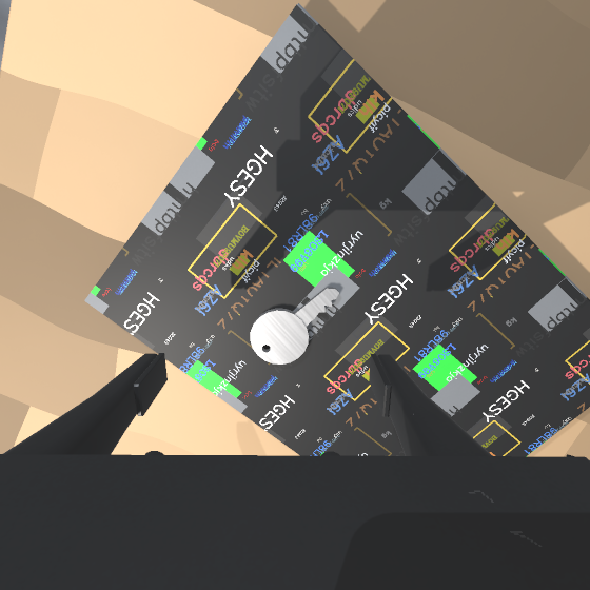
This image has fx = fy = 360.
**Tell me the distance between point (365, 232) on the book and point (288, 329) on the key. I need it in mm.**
57

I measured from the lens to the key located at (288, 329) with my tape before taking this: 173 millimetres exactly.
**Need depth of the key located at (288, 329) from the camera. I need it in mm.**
173

